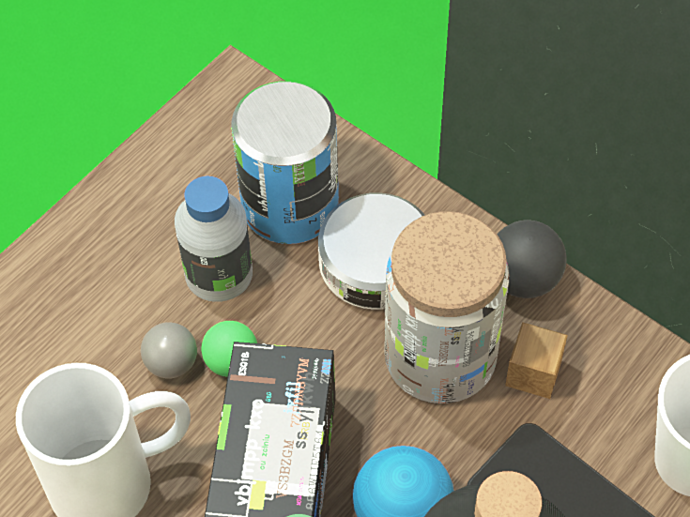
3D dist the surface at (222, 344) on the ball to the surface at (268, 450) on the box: 11 cm
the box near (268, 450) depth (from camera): 98 cm
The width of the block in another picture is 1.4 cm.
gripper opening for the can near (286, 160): 7 cm
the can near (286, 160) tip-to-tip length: 12 cm
